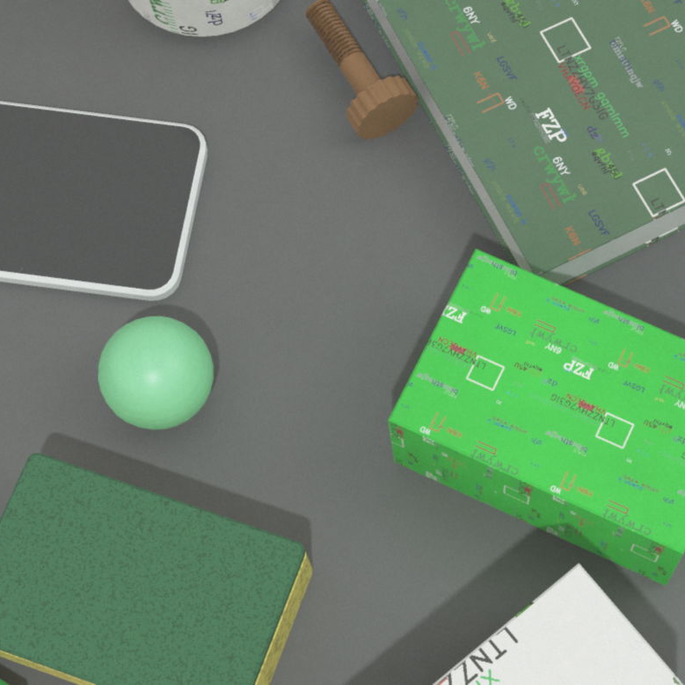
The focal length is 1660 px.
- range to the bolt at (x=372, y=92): 661 millimetres
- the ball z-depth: 606 millimetres
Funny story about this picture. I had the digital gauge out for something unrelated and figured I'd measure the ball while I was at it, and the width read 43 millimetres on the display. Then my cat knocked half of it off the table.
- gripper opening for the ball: 43 millimetres
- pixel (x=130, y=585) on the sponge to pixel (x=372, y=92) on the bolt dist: 222 millimetres
